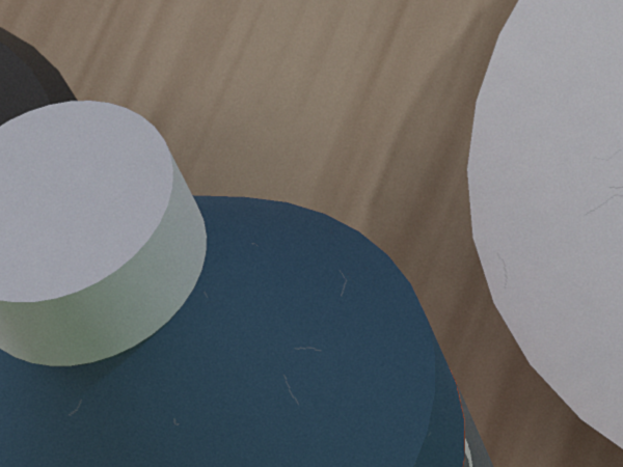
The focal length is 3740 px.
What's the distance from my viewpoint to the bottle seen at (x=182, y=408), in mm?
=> 450 mm
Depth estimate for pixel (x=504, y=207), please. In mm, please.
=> 598 mm
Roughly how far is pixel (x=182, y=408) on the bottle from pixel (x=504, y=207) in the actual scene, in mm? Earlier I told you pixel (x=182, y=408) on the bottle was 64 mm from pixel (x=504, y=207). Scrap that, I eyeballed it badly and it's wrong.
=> 157 mm
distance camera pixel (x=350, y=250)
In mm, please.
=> 479 mm
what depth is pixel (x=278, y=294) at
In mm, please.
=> 460 mm
